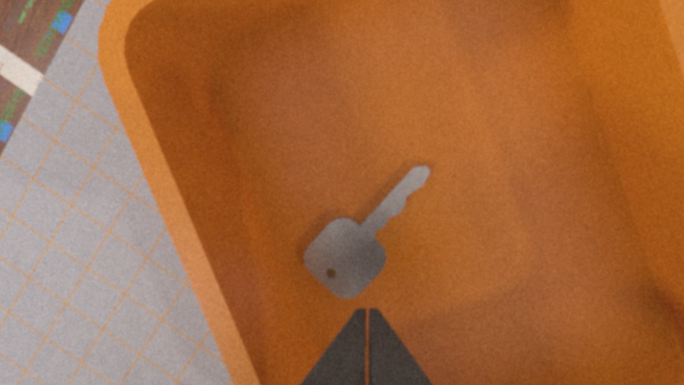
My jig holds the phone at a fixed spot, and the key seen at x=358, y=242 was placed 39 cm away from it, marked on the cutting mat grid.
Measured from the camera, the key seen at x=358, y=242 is 39 cm away.
